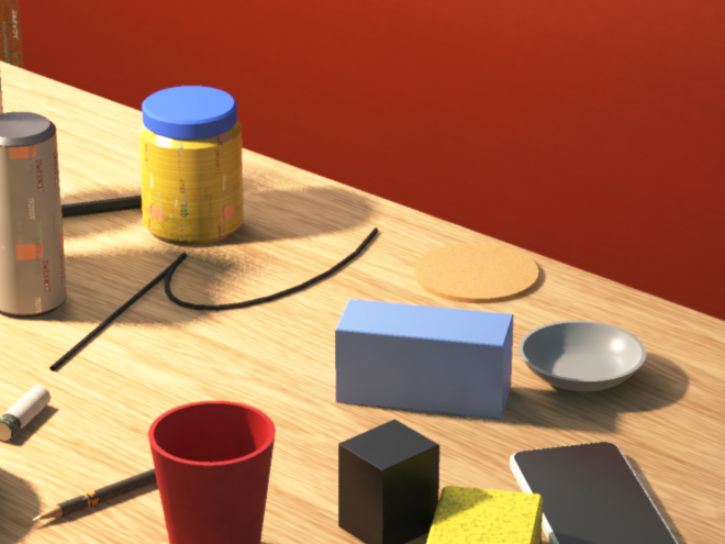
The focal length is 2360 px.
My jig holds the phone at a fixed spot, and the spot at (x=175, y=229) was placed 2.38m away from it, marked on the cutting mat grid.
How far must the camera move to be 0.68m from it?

1.7m

